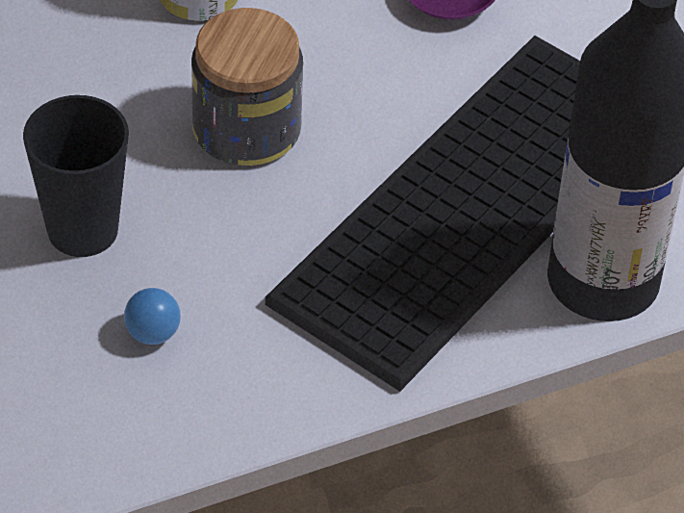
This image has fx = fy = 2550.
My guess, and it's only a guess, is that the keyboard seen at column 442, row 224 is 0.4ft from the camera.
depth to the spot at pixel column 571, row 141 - 6.1ft
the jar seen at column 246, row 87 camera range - 6.5ft
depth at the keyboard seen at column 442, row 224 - 6.5ft
